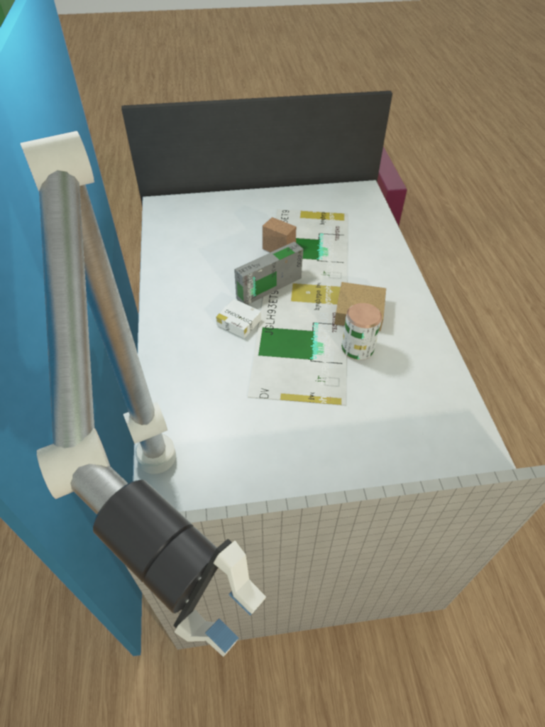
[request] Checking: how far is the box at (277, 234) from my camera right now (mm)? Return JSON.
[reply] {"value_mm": 1337}
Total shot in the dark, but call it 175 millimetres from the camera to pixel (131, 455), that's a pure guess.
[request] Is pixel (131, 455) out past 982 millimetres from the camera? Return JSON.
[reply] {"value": true}
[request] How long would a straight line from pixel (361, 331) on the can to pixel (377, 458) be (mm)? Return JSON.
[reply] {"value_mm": 262}
